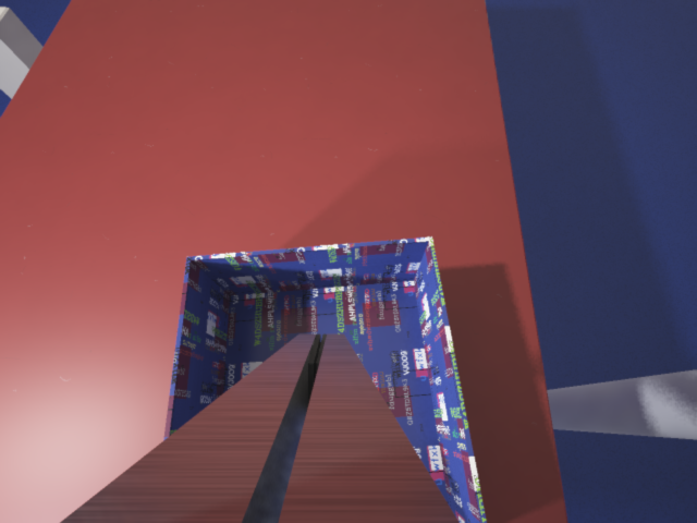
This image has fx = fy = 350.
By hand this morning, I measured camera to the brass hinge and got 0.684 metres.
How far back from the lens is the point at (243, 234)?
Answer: 0.364 metres.
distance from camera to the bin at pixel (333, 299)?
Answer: 0.329 metres.
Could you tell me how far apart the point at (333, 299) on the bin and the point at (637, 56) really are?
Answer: 2.333 metres.
